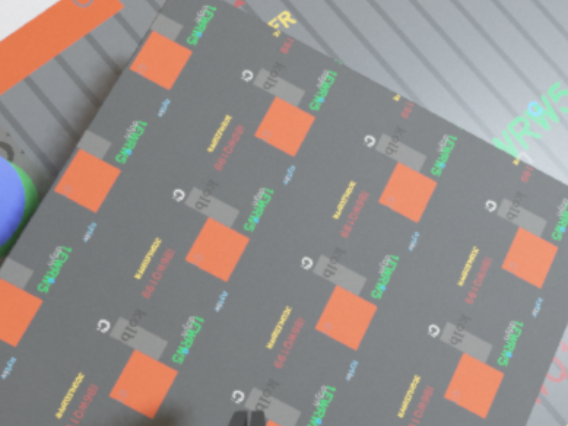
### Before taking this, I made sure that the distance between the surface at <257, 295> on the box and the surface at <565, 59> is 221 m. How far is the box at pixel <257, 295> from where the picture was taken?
About 163 millimetres.

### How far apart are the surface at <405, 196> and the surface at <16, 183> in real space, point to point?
About 164 millimetres.

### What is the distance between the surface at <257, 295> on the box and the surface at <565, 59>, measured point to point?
221 m can't be right. It looks like about 221 millimetres.

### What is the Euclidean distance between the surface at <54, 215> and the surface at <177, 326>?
About 58 millimetres.

